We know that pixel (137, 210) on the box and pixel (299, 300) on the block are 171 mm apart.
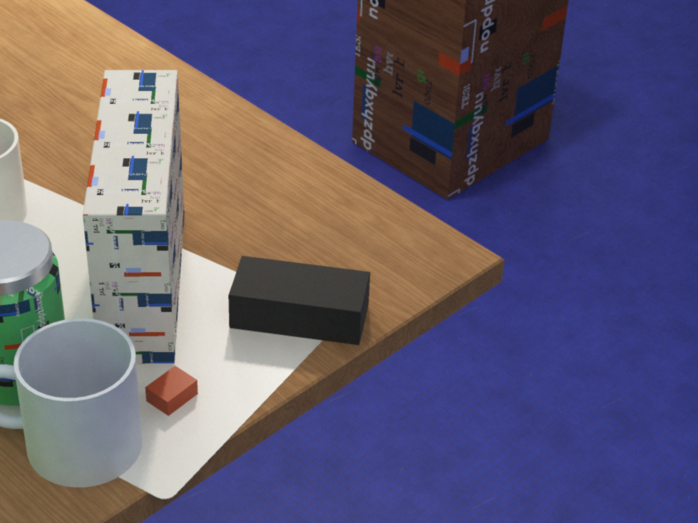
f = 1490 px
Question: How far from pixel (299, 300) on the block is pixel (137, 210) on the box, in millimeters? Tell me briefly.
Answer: That's given as 171 mm.

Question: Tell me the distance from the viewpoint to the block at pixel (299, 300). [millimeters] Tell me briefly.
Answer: 1209 mm from the camera.

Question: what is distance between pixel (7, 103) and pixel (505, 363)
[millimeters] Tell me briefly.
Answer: 1245 mm

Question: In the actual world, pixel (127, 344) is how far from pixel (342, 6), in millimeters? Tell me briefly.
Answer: 2429 mm

